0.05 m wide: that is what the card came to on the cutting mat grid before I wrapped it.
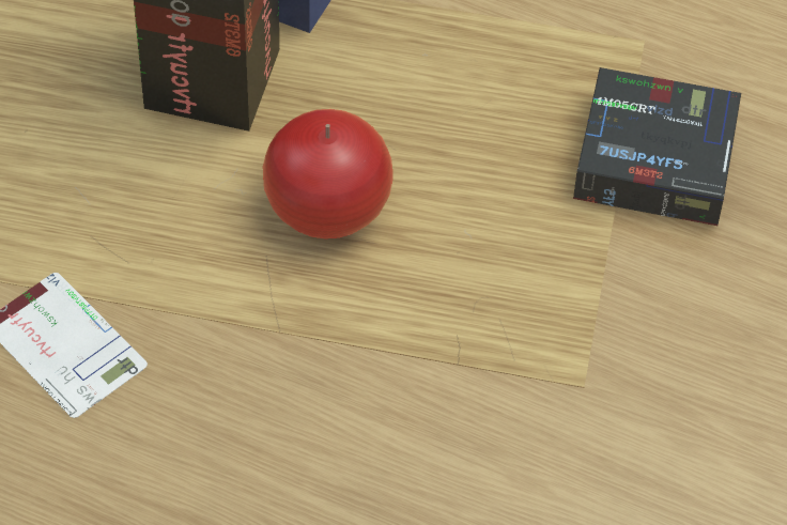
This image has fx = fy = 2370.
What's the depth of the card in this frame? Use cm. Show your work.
Real size ≈ 5.0 cm (from the question)
Edges: (31, 376), (97, 312)
Size in the image = sqrt((97 - 31)^2 + (376 - 312)^2) = 92 px
Distance = focal length * real size / size in the image = 2370 * 5.0 / 92 = 128.8 cm
